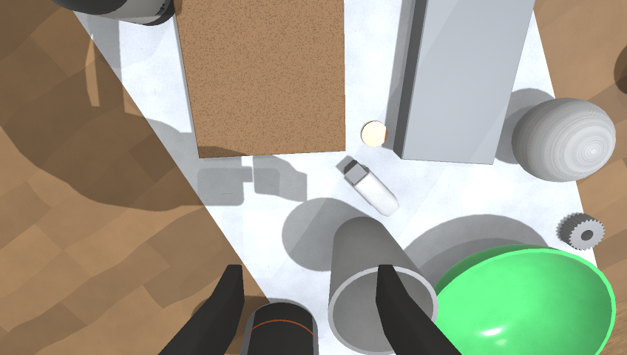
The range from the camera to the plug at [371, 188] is 0.249 meters.
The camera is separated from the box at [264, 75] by 0.209 meters.
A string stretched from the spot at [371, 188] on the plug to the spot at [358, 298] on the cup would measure 0.083 meters.
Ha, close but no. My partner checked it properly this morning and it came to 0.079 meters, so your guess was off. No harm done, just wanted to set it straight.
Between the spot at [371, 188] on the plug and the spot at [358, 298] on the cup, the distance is 0.079 meters.
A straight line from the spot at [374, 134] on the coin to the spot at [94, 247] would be 0.236 meters long.
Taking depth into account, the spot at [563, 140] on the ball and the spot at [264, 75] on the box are 0.179 meters apart.
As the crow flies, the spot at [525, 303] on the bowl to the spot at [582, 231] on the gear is 0.077 meters.
